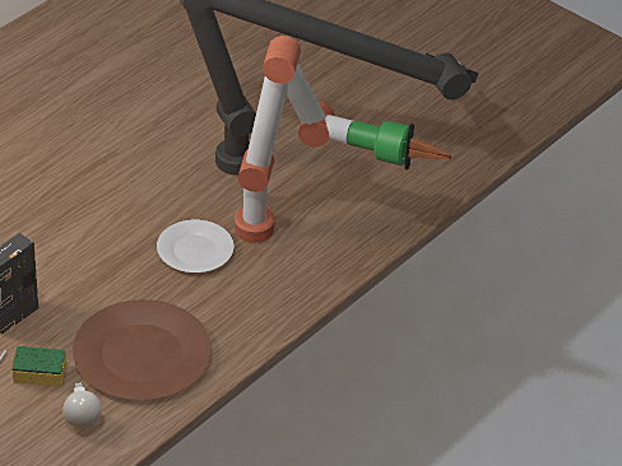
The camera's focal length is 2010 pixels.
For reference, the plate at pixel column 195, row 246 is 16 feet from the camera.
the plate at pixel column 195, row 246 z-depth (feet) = 16
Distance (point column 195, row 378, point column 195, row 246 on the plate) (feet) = 1.5
